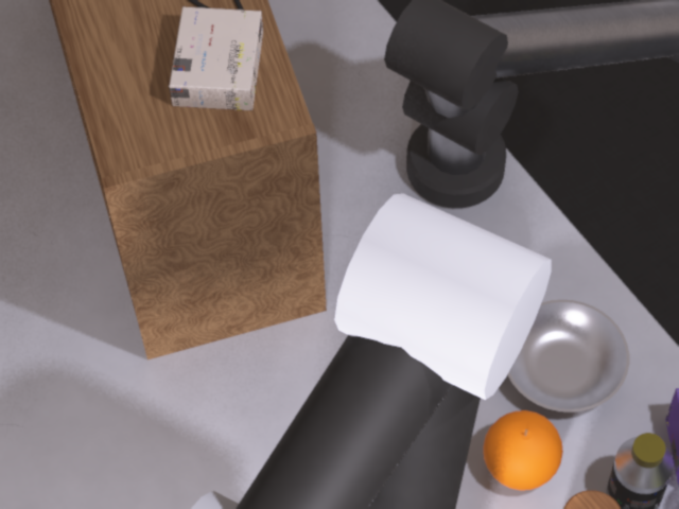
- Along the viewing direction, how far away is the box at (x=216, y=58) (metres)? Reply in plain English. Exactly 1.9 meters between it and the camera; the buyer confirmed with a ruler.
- 1.9 meters, going by the figure you gave.
